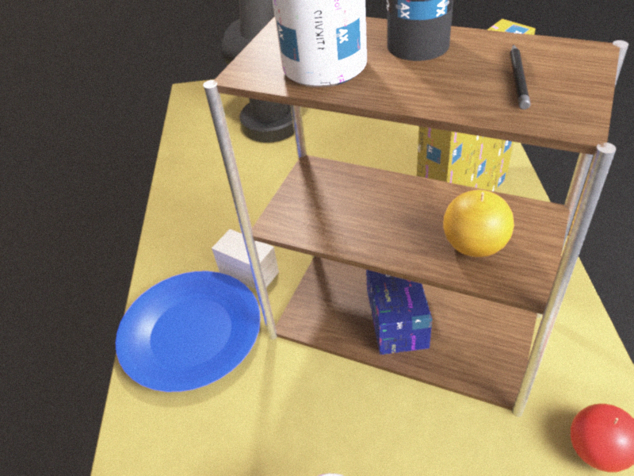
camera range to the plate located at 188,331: 0.86 m.
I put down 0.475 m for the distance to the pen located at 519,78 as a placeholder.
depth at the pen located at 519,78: 0.492 m.
